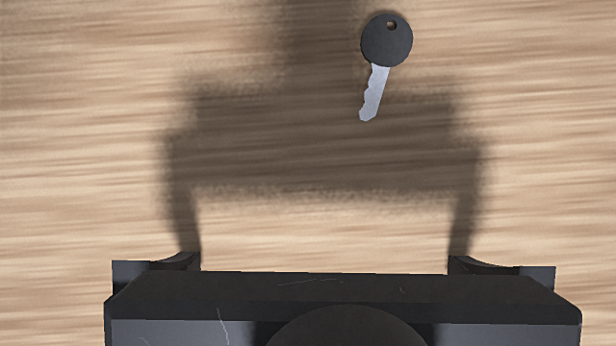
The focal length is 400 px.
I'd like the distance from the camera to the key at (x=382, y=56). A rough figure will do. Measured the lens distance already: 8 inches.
8 inches.
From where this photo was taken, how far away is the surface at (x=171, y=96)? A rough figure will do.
8 inches.
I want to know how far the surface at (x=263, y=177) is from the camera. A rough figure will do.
9 inches.
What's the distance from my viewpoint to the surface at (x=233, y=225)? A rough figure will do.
9 inches.
